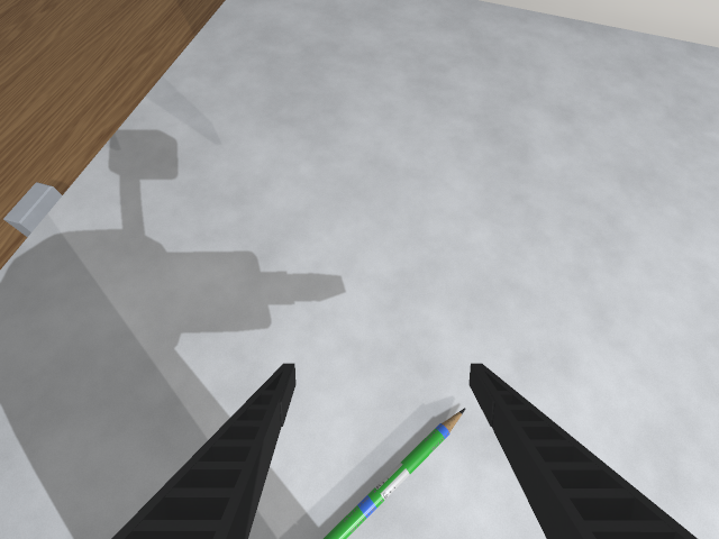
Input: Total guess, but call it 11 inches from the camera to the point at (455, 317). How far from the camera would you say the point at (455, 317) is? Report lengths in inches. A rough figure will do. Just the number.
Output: 12
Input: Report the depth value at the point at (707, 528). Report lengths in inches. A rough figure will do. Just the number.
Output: 10
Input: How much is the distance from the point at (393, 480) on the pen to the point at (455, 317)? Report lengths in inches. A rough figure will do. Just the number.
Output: 5
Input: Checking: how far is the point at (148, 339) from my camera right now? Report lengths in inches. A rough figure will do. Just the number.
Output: 11
